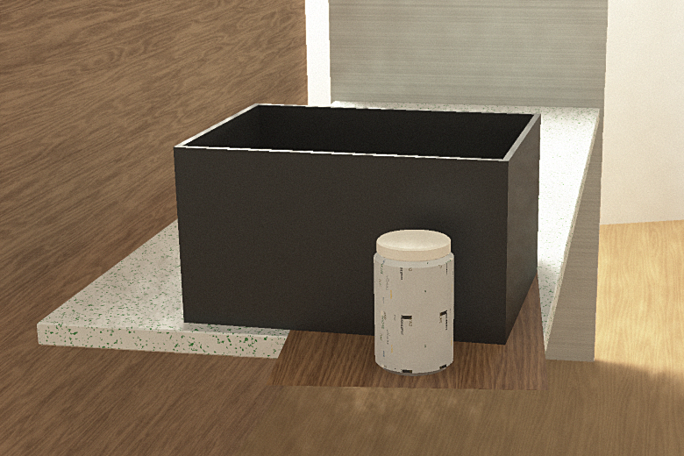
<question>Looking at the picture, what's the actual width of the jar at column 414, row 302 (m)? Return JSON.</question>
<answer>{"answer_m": 0.09}</answer>
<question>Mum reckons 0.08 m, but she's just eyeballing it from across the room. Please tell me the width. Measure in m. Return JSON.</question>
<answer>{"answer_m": 0.09}</answer>
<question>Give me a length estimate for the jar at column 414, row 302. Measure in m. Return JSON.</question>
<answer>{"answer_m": 0.16}</answer>
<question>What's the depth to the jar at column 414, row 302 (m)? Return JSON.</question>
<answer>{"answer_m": 1.43}</answer>
